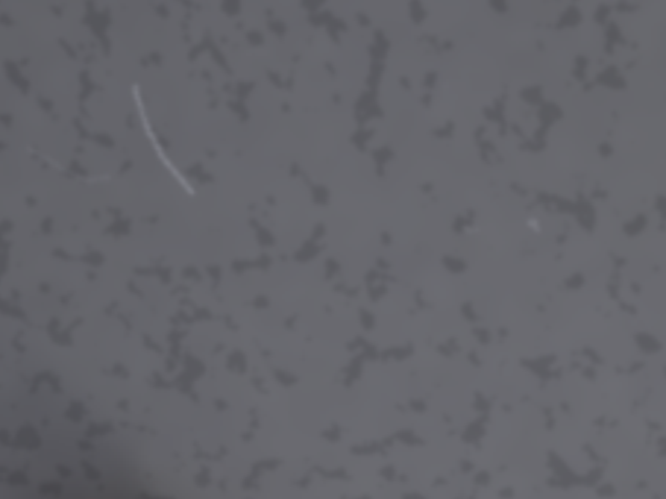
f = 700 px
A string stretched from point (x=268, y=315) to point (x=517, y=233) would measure 0.073 m.
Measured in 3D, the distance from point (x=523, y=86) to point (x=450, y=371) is 0.08 m.
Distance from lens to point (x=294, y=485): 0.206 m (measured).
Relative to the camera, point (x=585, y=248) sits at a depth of 0.171 m.
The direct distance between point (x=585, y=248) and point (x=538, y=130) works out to 0.032 m.
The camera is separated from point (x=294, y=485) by 0.206 m.
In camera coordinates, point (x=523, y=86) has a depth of 0.167 m.
